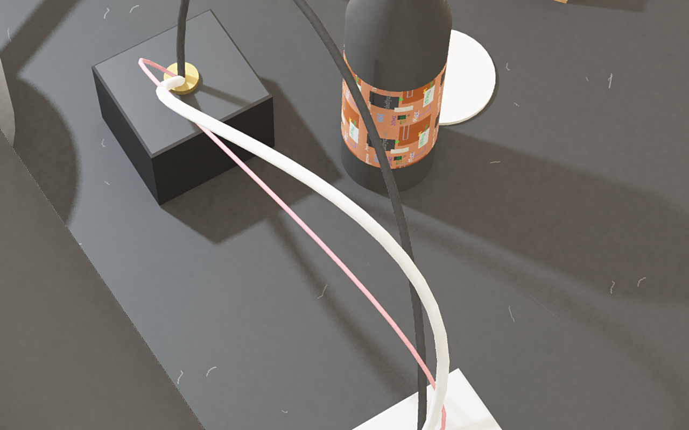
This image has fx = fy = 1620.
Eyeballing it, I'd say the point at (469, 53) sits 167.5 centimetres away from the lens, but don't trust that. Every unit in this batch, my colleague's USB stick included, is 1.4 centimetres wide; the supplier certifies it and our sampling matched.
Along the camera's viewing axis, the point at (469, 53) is 135 centimetres out.
